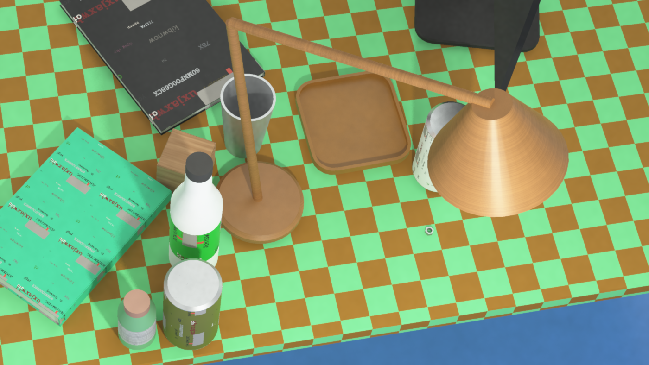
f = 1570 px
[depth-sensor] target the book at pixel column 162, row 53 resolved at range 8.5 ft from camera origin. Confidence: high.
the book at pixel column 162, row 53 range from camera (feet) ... 8.5
